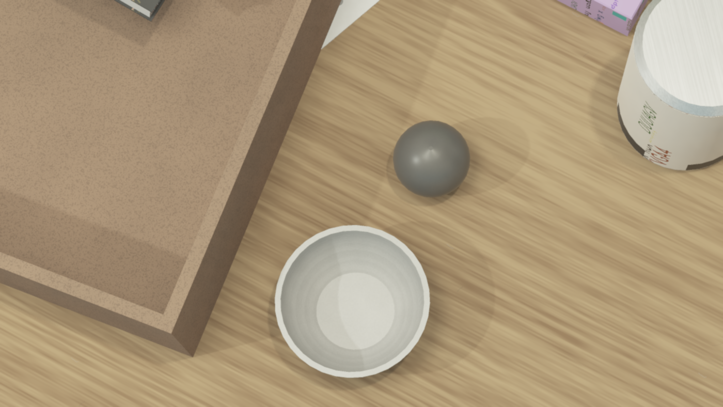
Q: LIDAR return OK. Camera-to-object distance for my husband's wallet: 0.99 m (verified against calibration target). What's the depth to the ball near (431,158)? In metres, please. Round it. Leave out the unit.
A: 0.95
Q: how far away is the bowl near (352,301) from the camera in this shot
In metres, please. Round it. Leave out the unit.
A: 0.97
